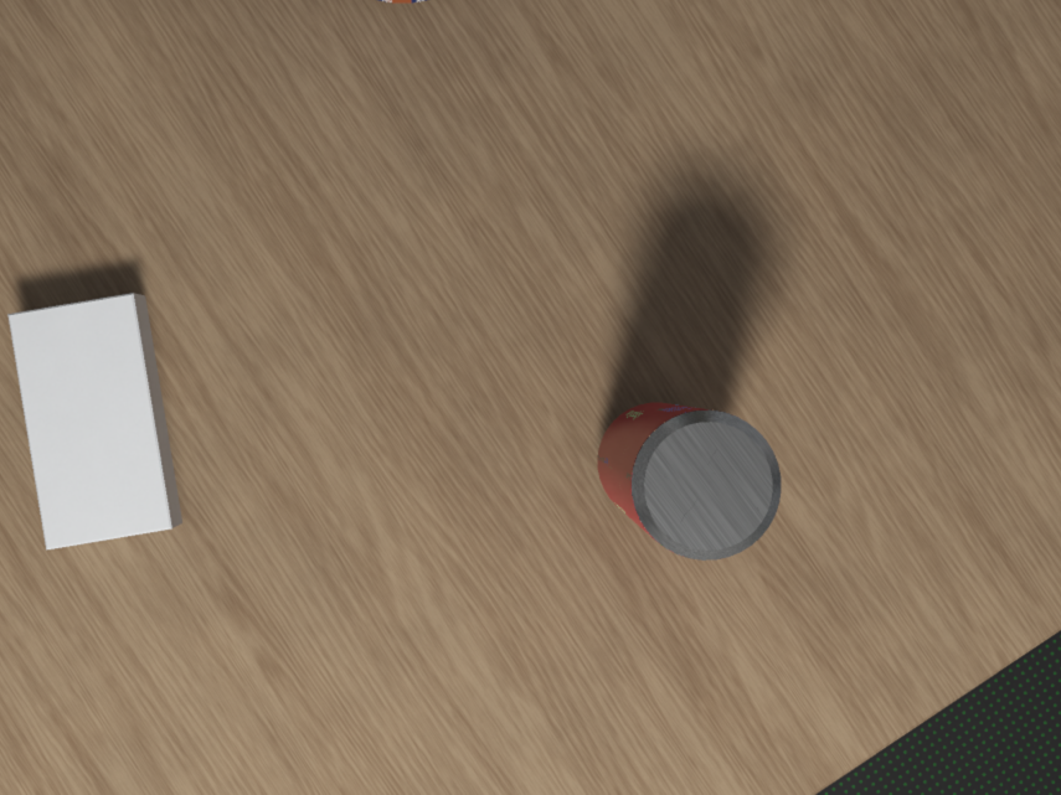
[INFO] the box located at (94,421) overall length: 0.1 m.
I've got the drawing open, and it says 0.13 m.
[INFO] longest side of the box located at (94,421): 0.13 m.
